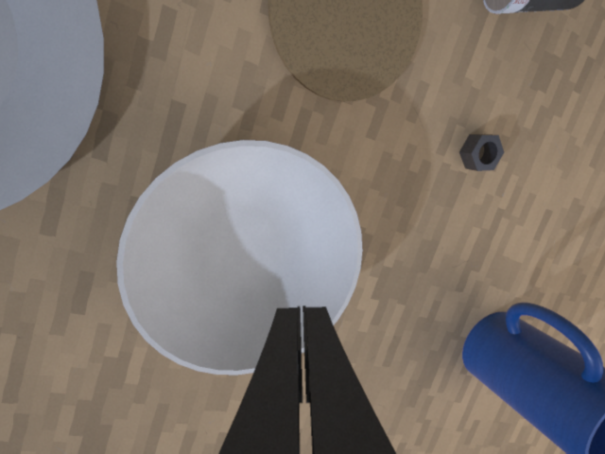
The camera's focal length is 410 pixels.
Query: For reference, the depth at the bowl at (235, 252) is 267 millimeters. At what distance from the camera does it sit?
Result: 267 millimeters
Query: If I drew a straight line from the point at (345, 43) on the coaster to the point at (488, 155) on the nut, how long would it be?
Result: 140 millimeters
